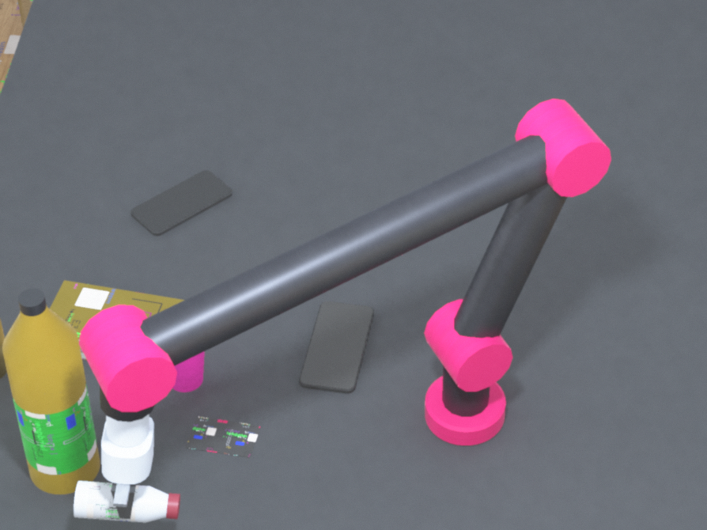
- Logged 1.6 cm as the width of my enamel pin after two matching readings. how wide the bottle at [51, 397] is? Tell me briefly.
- It measures about 9 cm.
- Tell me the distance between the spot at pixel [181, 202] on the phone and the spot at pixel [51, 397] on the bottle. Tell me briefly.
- I'd say 57 cm.
